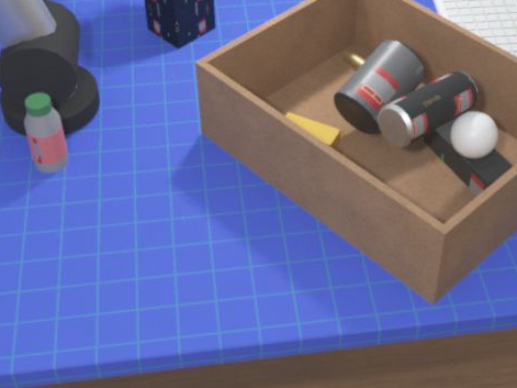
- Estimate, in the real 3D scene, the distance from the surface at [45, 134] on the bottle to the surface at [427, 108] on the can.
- 466 mm
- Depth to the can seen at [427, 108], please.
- 1119 mm
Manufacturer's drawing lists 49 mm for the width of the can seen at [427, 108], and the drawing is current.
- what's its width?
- 49 mm
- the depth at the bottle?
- 1167 mm
